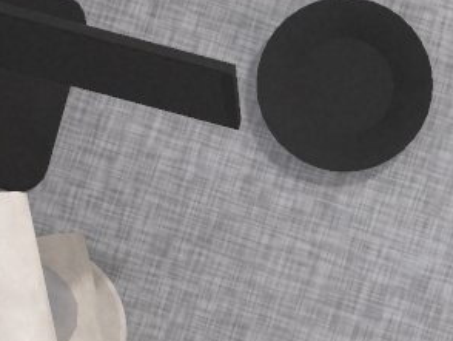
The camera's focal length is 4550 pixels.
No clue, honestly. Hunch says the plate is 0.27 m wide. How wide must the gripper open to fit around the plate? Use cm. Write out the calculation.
Distance ≈ 377.4 cm
Opposite edges: (267, 122), (423, 44)
Size in pixels = √((423 − 267)² + (122 − 44)²) = 174 px
Actual size = distance × size in pixels ÷ focal length = 377.4 × 174 ÷ 4550 = 14.4 cm
